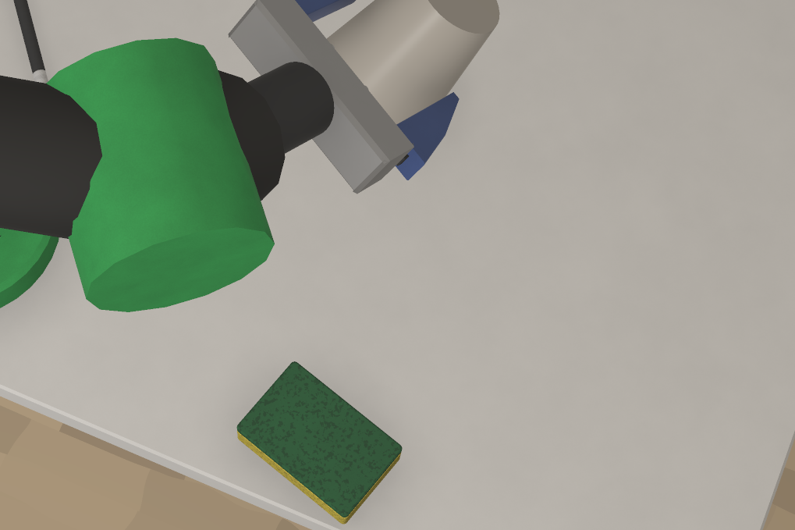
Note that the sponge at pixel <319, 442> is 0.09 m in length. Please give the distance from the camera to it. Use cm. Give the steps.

Actual size = 9.0 cm (your figure)
Endpoints: (263, 396), (374, 487)
Size in pixels = sqrt((374 - 263)**2 + (487 - 396)**2) = 144 px
Focal length ~ 1880 px
Depth = focal length * actual size / size in pixels = 1880 * 9.0 / 144 = 117.5 cm
